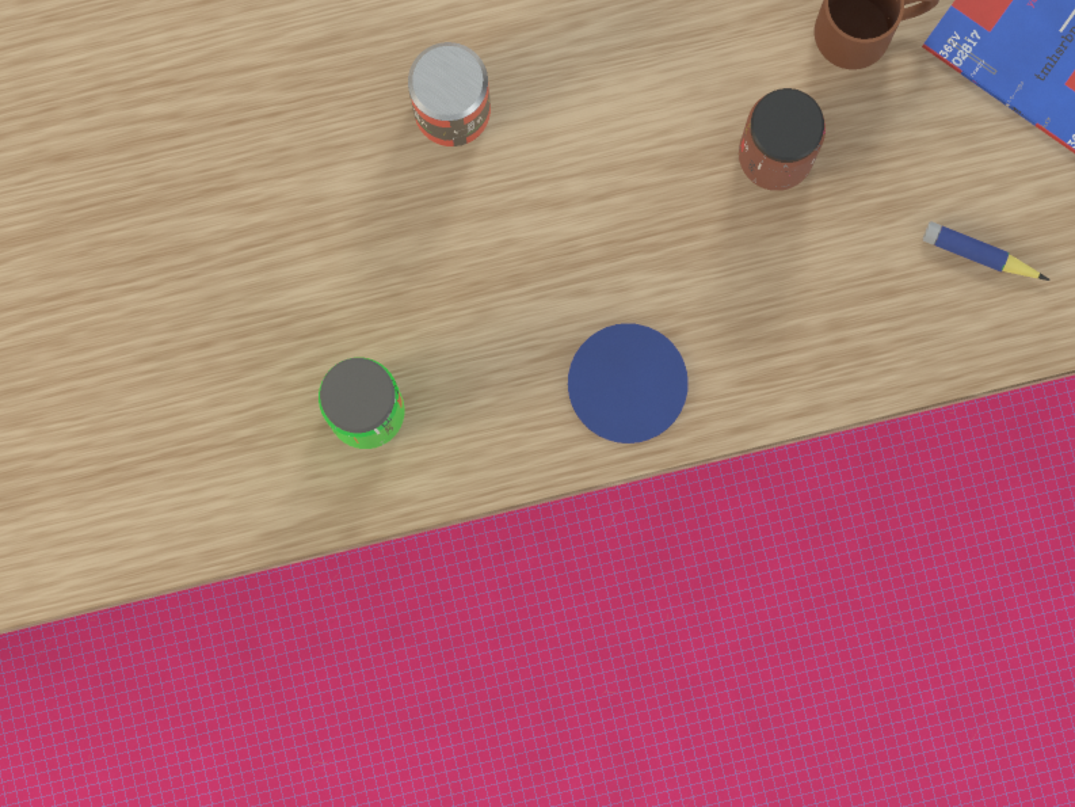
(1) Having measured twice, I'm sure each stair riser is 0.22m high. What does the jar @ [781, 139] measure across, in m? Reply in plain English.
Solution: roughly 0.06m
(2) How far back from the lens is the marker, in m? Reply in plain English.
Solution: It's about 2.67m away.
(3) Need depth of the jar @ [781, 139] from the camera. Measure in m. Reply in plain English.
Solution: I'd say 2.57m.
